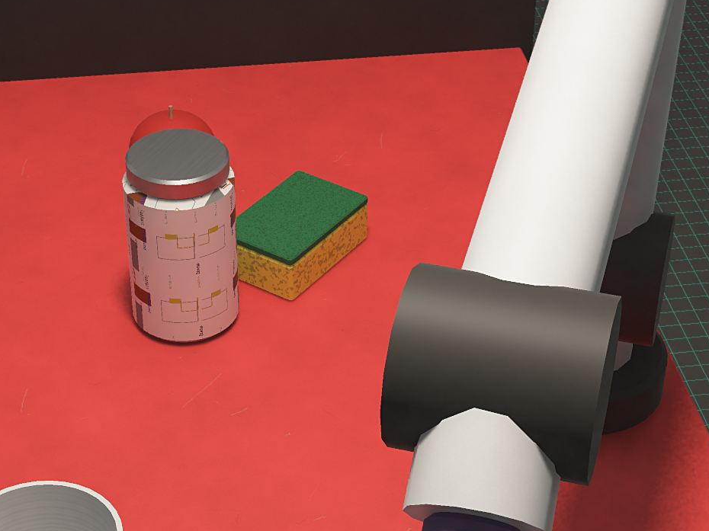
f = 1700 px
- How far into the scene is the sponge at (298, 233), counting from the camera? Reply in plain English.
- 48.4 inches.
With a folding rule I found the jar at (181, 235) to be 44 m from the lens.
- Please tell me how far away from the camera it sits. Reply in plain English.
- 44 m can't be right. It looks like about 44.3 inches.
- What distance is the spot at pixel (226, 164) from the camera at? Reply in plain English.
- About 44.4 inches from the camera.
